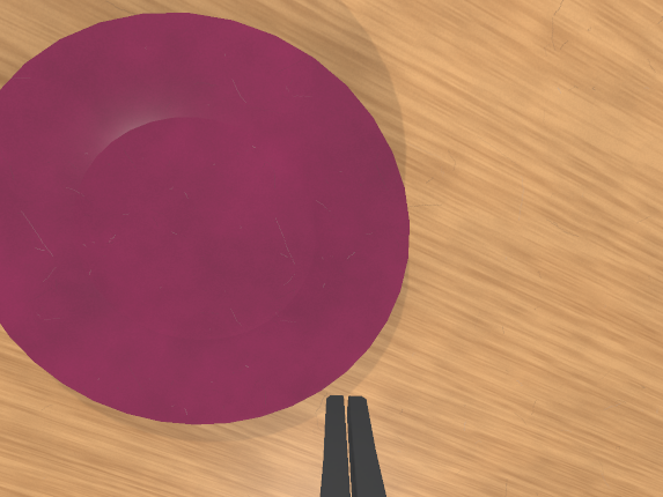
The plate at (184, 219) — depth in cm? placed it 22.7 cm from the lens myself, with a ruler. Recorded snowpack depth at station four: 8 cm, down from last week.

22.7

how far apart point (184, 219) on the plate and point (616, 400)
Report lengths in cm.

21.6

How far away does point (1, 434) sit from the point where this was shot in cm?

26.5

